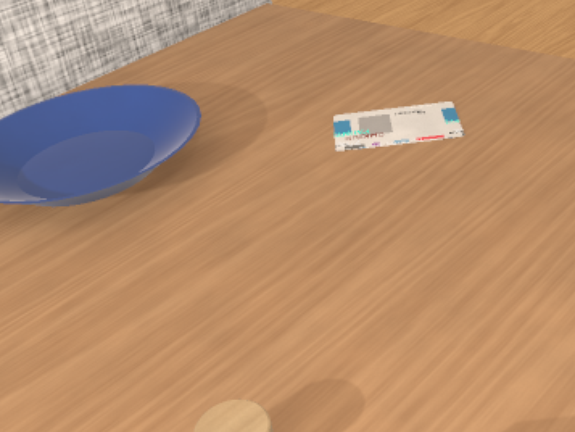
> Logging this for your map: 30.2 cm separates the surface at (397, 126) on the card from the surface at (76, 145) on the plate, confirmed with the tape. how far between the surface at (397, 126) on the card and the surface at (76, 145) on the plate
30.2 cm
